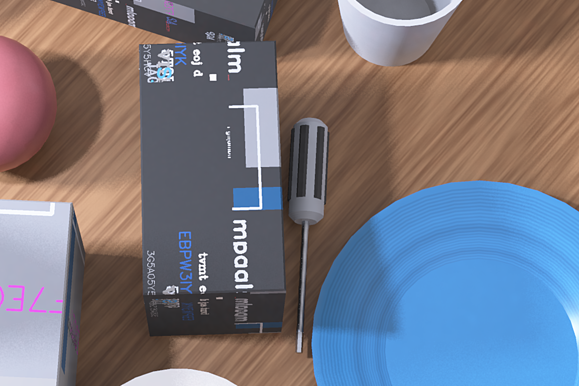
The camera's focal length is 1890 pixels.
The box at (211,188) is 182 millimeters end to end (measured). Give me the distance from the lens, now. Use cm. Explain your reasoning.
True size ≈ 18.2 cm, as given
Edge pixels: (207, 42), (215, 333)
Size in the image = √((215 - 207)² + (333 - 42)²) = 291 px
Distance from the camera = focal length · true size / size in the image = 1890 · 18.2 / 291 = 118.2 cm
